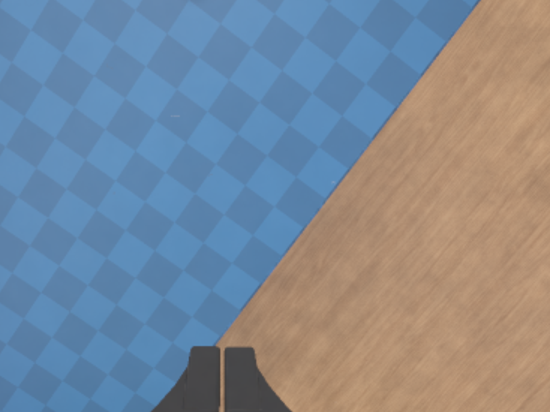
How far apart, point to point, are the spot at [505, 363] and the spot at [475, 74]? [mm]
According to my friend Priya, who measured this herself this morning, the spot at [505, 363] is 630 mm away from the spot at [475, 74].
630 mm
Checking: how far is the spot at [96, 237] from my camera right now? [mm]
approximately 246 mm
